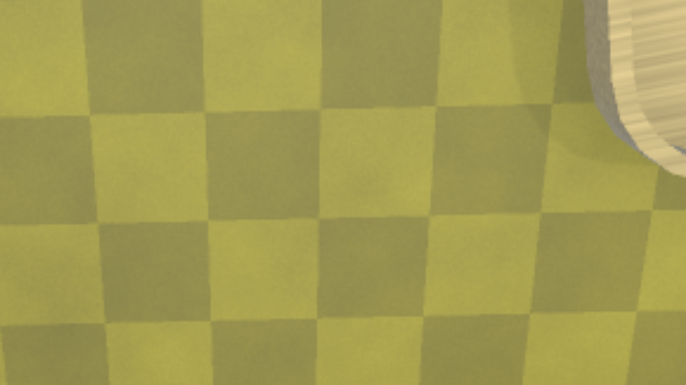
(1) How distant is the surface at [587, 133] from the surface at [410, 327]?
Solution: 6.2cm
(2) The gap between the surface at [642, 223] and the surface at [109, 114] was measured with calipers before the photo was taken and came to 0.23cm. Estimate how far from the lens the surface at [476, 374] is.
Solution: 24.7cm
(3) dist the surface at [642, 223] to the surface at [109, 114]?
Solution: Roughly 12.9cm. The 0.23cm figure must have the wrong number or unit.
